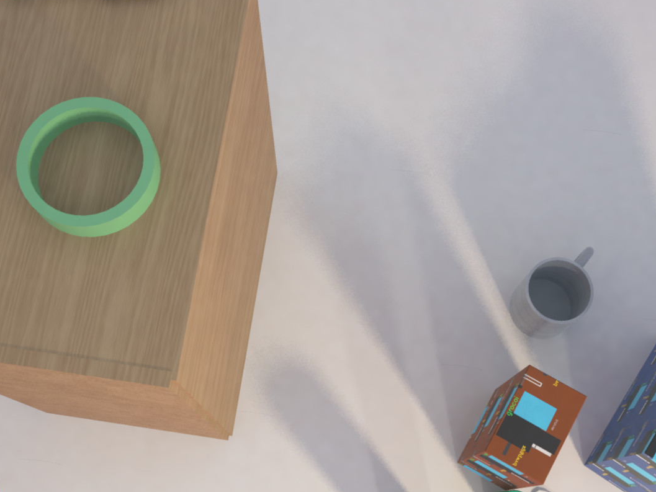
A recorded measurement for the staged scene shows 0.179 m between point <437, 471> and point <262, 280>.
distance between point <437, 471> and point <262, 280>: 0.179 m
